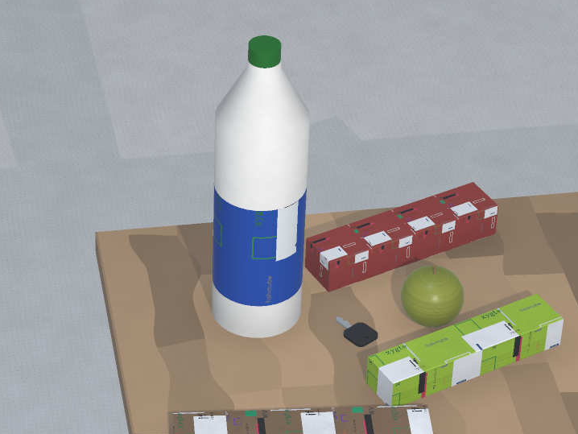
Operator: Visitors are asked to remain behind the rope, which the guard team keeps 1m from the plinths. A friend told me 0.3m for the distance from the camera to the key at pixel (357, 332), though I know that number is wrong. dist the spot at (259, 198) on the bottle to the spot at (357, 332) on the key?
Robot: Roughly 0.2m in a straight line.
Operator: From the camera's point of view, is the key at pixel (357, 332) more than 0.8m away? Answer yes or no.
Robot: Yes.
